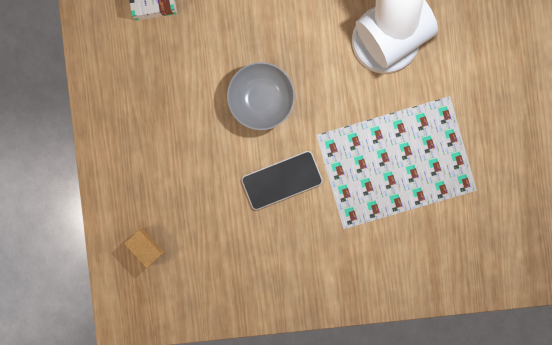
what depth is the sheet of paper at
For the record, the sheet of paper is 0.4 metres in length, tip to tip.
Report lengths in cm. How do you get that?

Physical span ≈ 40.0 cm (as stated)
Edges: (330, 181), (463, 143)
Apparent span = √((463 - 330)² + (181 - 143)²) = 138 px
Focal length ≈ 610 px
Distance from the camera = focal length × physical span / apparent span = 610 × 40.0 / 138 = 176.8 cm
